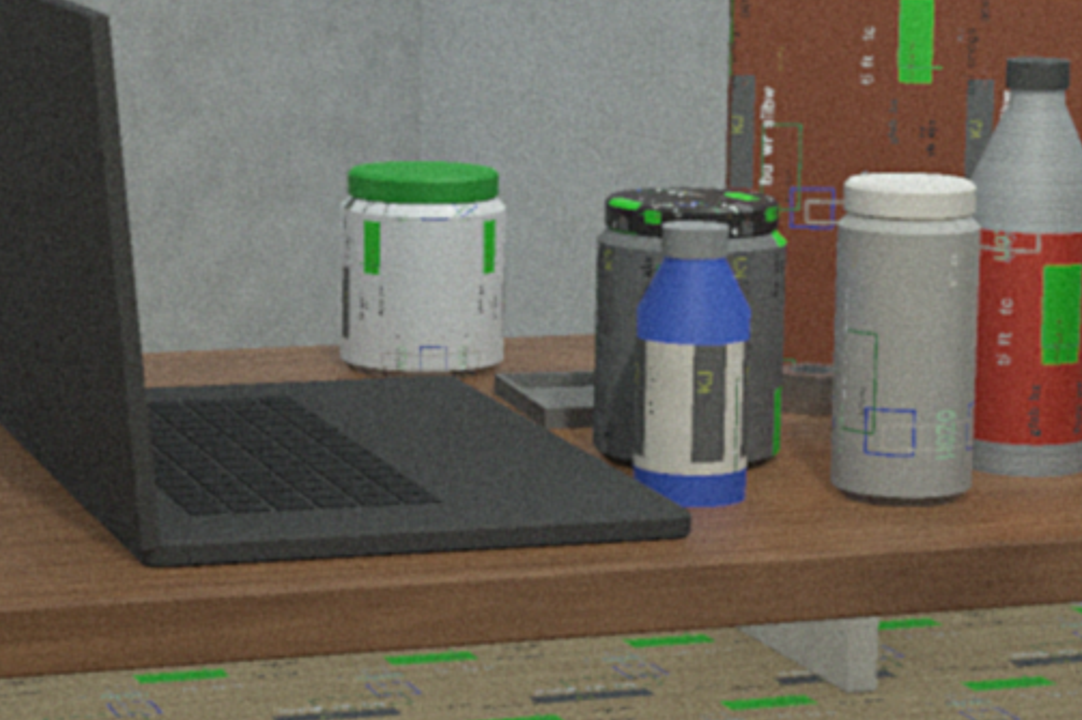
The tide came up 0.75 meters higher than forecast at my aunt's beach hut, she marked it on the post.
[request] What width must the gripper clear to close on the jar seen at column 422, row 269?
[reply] 0.09 meters
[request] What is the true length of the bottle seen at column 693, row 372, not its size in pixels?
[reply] 0.13 meters
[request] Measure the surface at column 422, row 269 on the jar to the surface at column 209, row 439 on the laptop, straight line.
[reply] 0.26 meters
